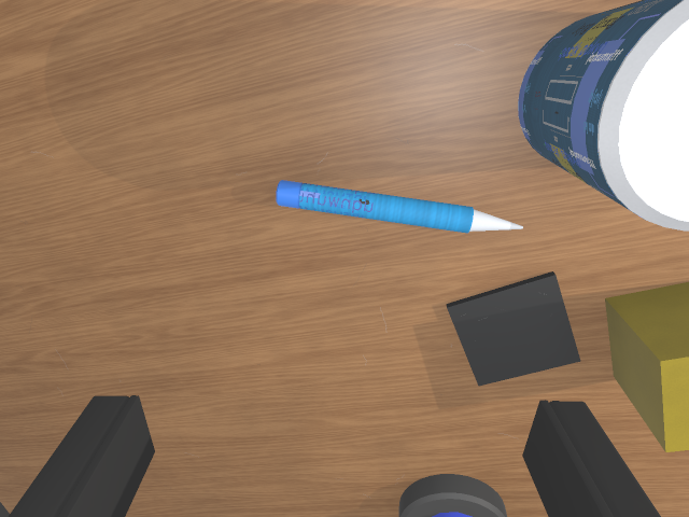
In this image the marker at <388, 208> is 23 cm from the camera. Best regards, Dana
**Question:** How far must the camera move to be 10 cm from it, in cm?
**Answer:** 13

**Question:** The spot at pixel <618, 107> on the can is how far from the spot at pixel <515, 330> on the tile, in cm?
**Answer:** 17

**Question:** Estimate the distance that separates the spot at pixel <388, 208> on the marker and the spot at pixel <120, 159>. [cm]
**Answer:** 17

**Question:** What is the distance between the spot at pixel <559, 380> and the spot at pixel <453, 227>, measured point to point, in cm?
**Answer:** 14

